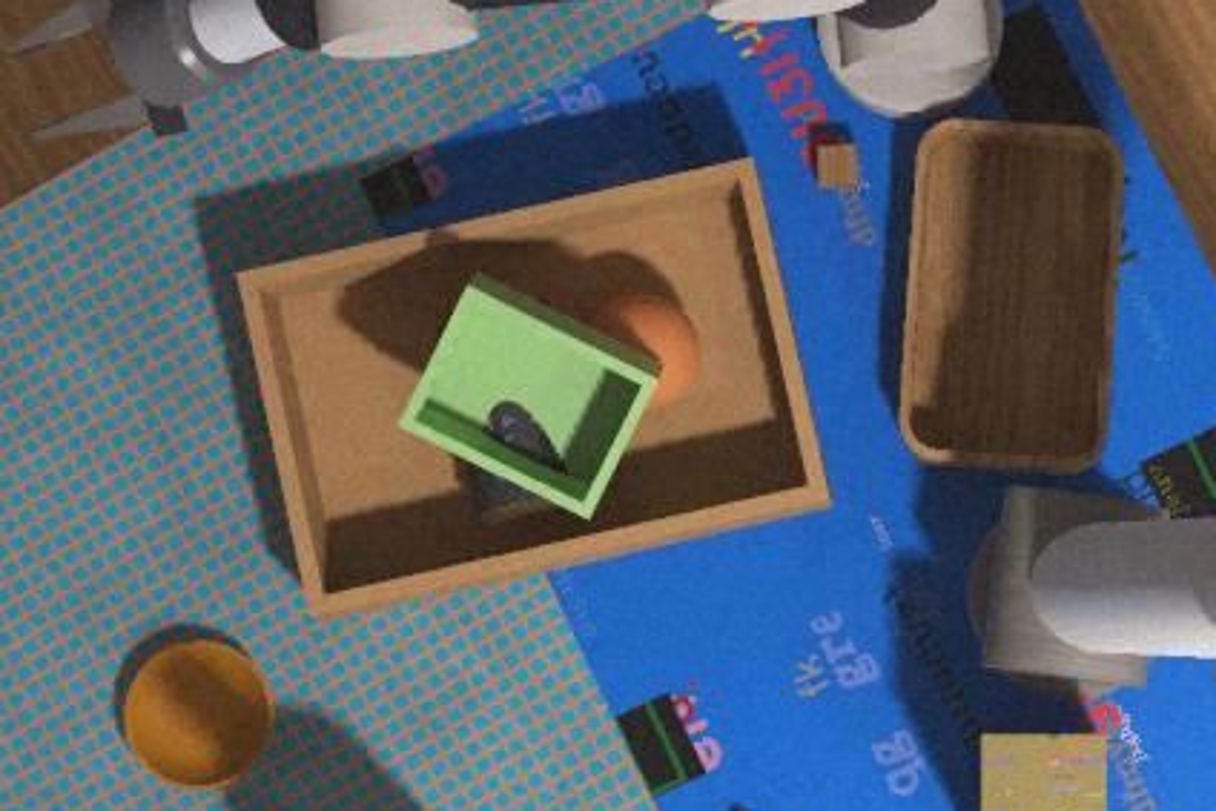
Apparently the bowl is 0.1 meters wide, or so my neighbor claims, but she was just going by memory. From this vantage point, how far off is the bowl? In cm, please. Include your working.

Real size: about 8.4 cm
Opposite edges: (124, 716), (271, 716)
Size in the image = 271 - 124 = 147 px
Focal length: about 4170 px
Distance from the camera = focal length * real size / size in the image = 4170 * 8.4 / 147 = 238.3 cm
